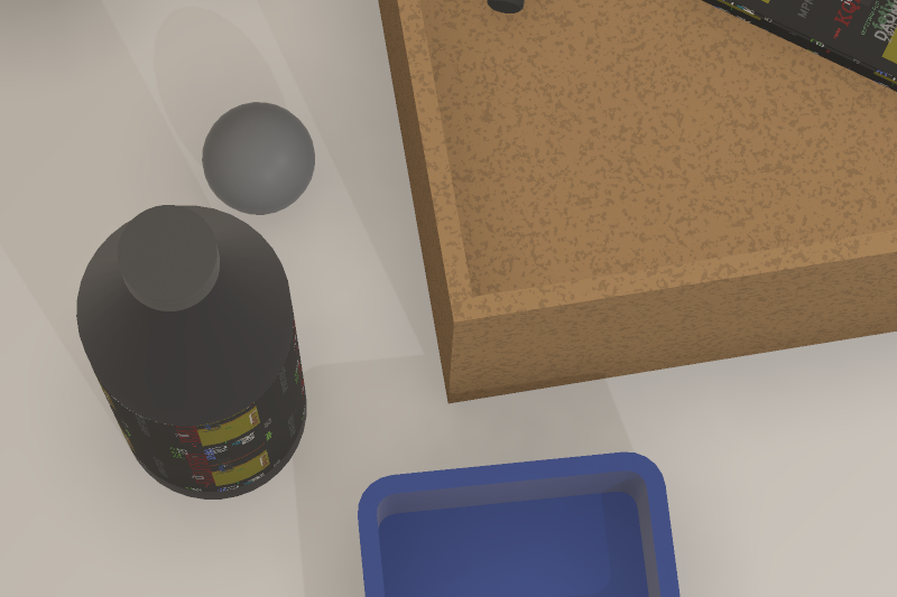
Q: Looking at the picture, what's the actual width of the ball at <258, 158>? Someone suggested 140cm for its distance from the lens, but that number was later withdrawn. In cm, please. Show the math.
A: Distance ≈ 99.0 cm
Edges: (202, 158), (314, 158)
Size in pixels = 314 - 202 = 112 px
Focal length ≈ 2640 px
Actual size = distance · size in pixels / focal length = 99.0 · 112 / 2640 = 4.2 cm
